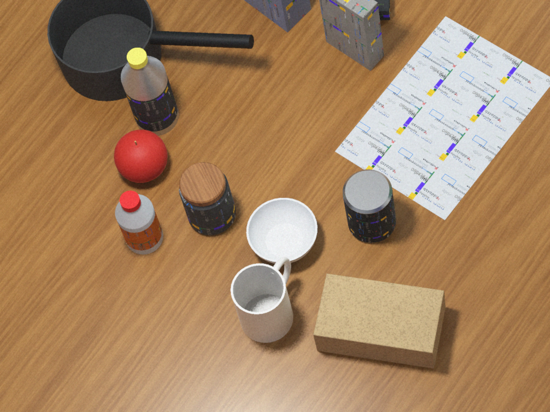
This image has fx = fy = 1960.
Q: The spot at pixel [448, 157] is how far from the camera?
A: 3.03m
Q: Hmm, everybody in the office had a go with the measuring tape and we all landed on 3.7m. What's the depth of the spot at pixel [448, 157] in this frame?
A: 3.7m
